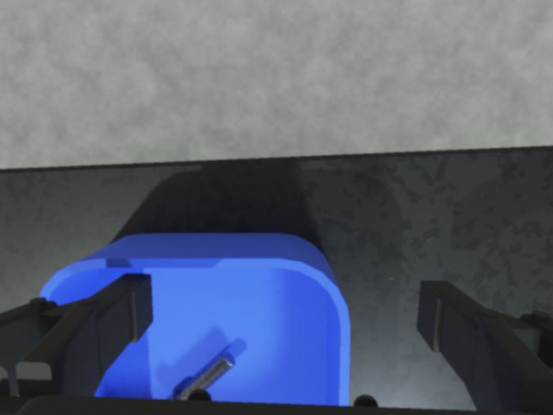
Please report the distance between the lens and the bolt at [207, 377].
17.5 centimetres
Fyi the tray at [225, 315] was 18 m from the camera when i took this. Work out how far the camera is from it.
About 18 centimetres, going by the photo. Is 18 m a typo?
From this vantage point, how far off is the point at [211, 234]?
17.4 centimetres
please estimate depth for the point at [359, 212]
17.4 centimetres
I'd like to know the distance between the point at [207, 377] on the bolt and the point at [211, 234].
6.9 centimetres
